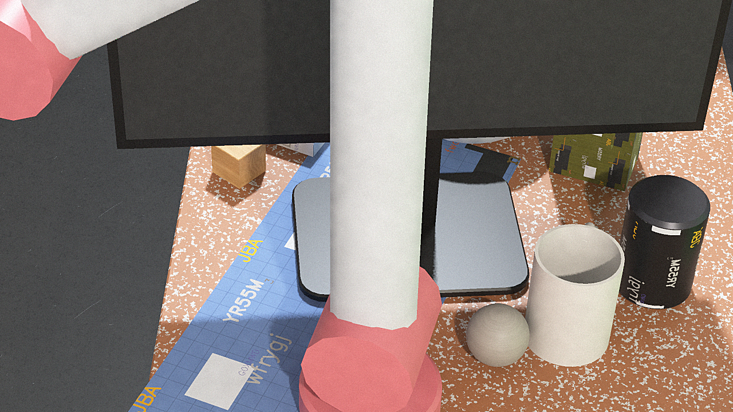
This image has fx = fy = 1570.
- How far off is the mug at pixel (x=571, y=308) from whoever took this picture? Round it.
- ~137 centimetres
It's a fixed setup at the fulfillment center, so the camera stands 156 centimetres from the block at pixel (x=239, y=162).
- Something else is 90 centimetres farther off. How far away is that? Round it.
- 246 centimetres
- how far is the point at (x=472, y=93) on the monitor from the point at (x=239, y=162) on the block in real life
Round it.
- ~27 centimetres
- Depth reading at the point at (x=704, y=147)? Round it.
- ~166 centimetres
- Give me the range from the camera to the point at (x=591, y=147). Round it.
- ~158 centimetres
